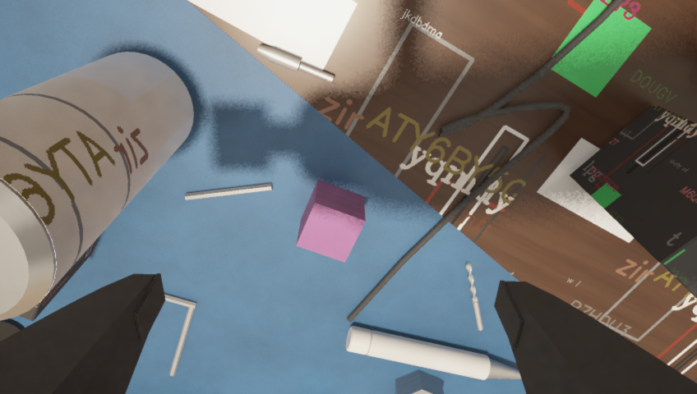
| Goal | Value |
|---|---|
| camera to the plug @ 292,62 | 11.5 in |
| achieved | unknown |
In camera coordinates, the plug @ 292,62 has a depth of 8.6 in.
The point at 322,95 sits 9.2 in from the camera.
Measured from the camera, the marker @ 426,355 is 11.7 in away.
